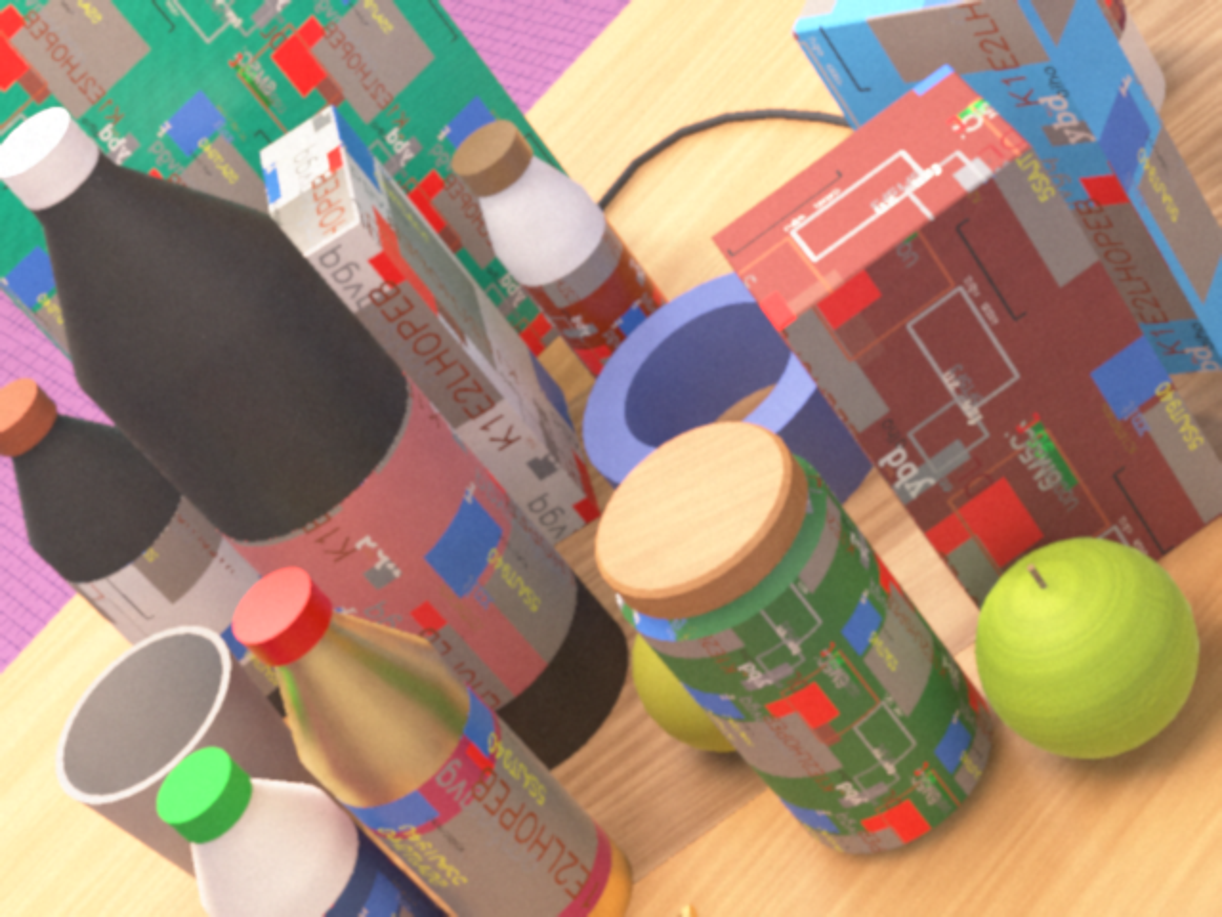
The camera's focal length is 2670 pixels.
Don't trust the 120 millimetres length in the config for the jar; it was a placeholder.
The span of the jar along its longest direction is 157 millimetres.
